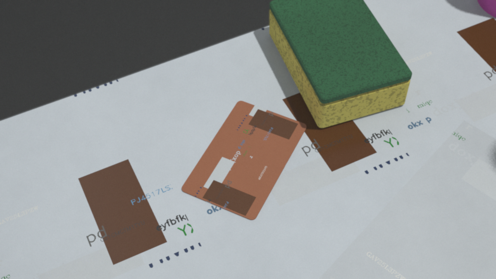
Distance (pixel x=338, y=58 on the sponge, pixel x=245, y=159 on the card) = 0.096 metres
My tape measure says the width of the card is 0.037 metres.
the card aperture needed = 0.037 metres
